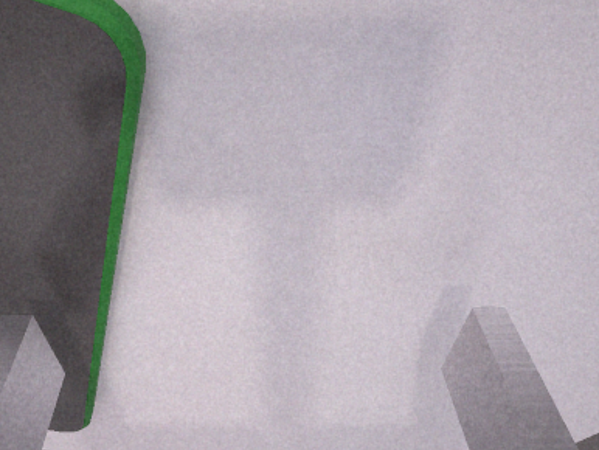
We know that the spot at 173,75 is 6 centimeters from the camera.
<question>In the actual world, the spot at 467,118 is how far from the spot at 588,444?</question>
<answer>12 centimeters</answer>
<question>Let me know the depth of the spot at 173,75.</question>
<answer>That's given as 6 centimeters.</answer>
